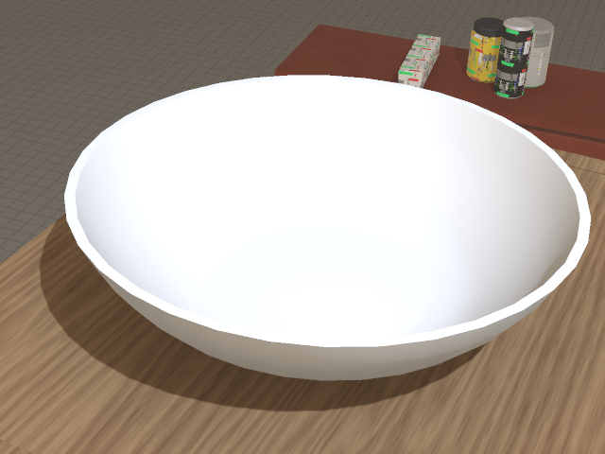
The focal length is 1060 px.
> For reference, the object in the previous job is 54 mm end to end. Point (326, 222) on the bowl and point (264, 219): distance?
The 3D distance between point (326, 222) on the bowl and point (264, 219) comes to 21 mm.
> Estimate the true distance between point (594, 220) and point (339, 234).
The straight-line distance between point (594, 220) and point (339, 234) is 93 mm.
